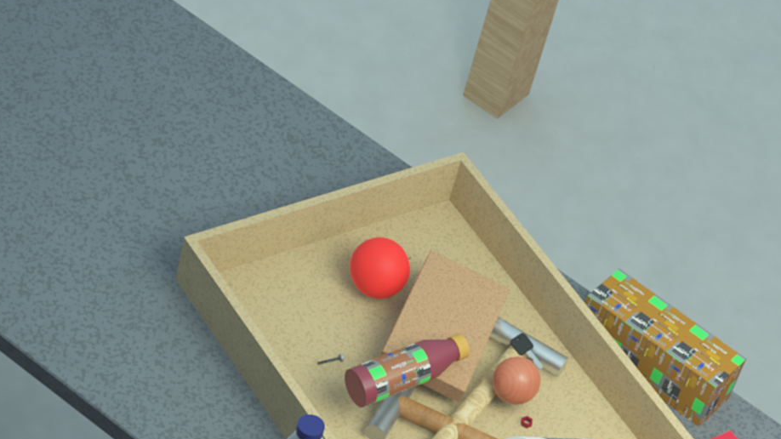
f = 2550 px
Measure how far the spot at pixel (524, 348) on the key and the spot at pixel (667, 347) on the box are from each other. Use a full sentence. A string stretched from the spot at pixel (524, 348) on the key to the spot at pixel (667, 347) on the box would measure 0.6 ft.
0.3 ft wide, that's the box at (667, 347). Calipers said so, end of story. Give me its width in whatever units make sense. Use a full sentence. Edge to edge, the box at (667, 347) spans 0.3 ft.
